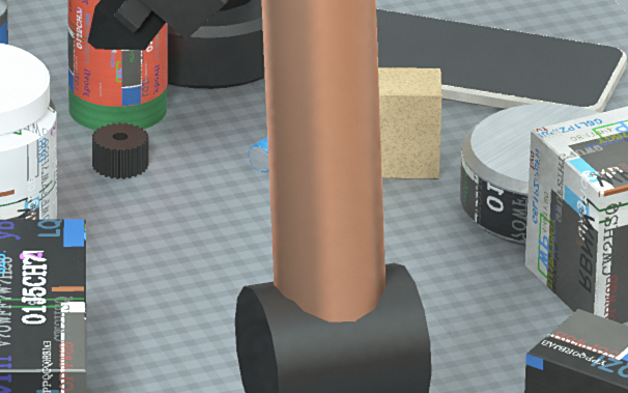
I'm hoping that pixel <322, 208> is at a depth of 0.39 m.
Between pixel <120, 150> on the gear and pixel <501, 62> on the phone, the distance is 0.21 m.
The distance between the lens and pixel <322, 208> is 2.12 m.
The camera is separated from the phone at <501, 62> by 2.59 m.
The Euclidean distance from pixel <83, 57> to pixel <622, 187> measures 0.31 m.
